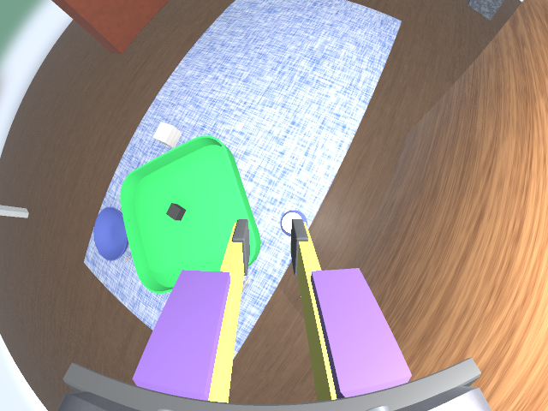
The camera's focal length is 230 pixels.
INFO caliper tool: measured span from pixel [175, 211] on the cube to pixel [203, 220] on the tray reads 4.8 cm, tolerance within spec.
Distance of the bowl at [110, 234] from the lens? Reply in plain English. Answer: Measured from the camera, the bowl at [110, 234] is 39.7 cm away.
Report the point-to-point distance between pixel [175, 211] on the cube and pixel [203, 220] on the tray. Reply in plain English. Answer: As the crow flies, pixel [175, 211] on the cube to pixel [203, 220] on the tray is 4.8 cm.
